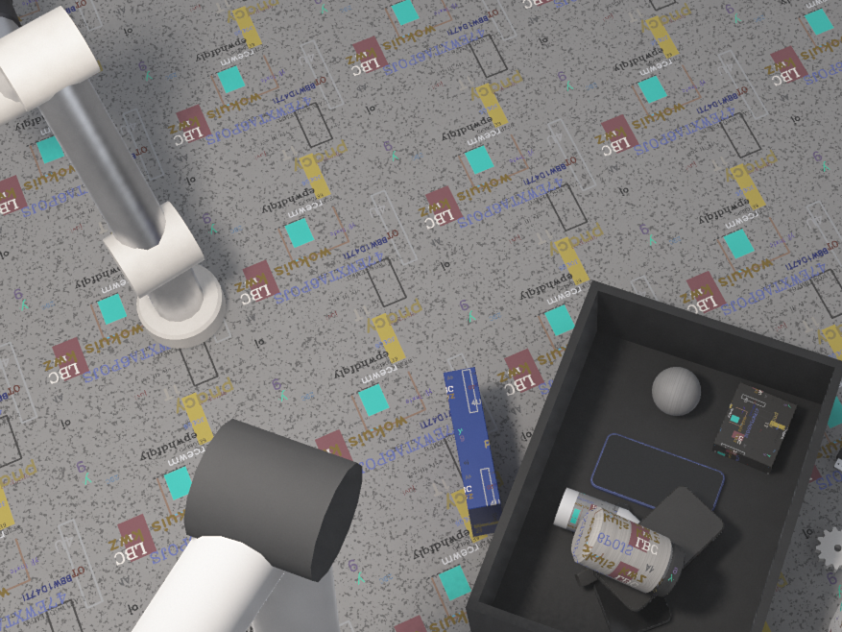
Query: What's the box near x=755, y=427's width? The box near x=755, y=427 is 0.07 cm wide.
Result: Roughly 0.07 metres. The 0.07 cm figure must have the wrong number or unit.
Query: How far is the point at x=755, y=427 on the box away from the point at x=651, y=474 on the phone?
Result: roughly 0.13 metres
